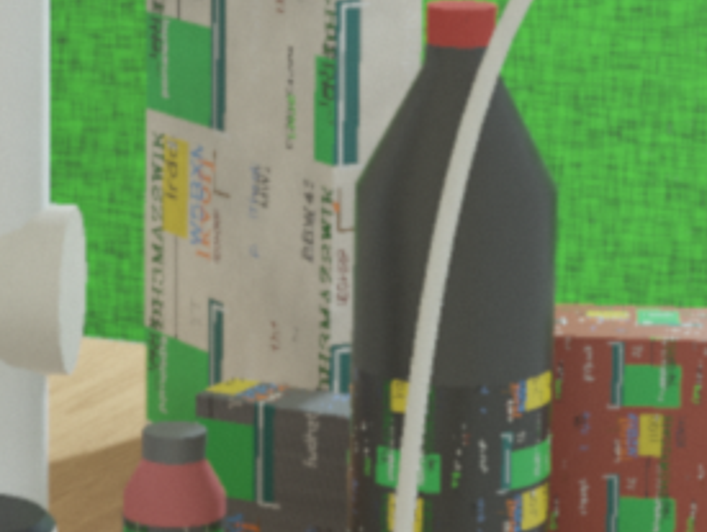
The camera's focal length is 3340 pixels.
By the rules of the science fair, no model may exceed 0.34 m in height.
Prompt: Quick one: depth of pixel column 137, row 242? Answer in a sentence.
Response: The depth of pixel column 137, row 242 is 4.98 m.

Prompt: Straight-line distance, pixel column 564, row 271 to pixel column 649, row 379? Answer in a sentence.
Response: Taking depth into account, pixel column 564, row 271 and pixel column 649, row 379 are 3.26 m apart.

